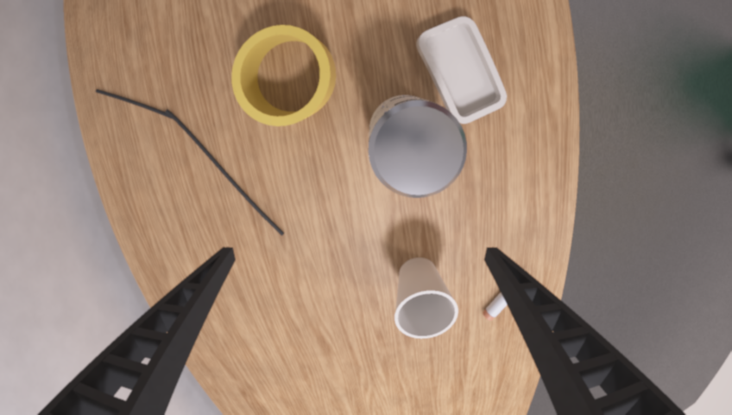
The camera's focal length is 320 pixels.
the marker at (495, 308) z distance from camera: 39.6 centimetres.
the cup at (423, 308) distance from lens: 36.7 centimetres.
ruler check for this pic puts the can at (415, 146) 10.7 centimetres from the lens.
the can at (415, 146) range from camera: 10.7 centimetres.
